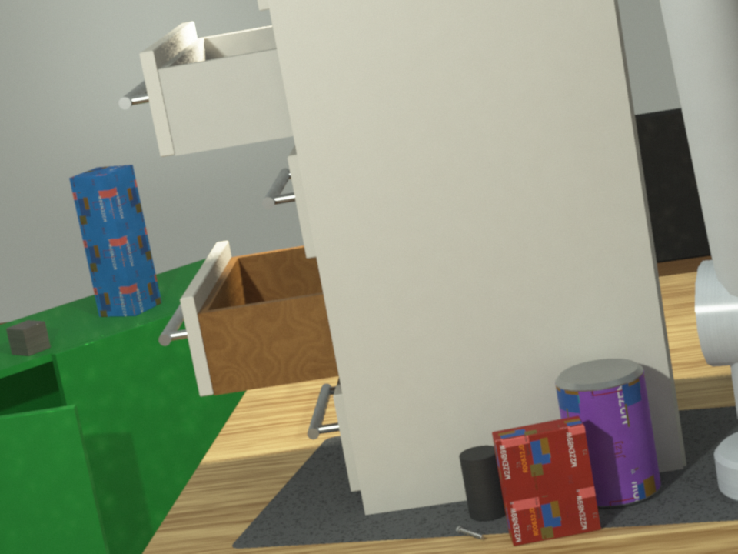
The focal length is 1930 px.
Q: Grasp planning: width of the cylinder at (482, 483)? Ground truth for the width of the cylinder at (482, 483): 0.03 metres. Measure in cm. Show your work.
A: Real span ≈ 3.0 cm (as stated)
Answer: 3.0 cm
